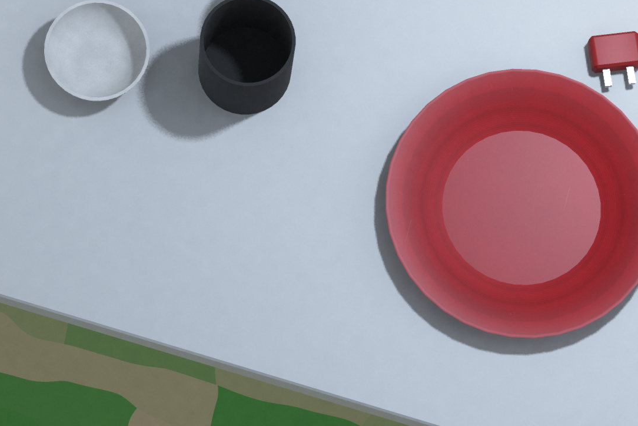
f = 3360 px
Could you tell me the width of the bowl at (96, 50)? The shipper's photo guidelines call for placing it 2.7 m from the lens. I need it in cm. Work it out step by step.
Depth ≈ 304.6 cm
Edges: (60, 86), (133, 13)
Span in pixels = √((133 - 60)² + (86 - 13)²) = 103 px
Real span = depth · span in pixels / focal length = 304.6 · 103 / 3360 = 9.3 cm
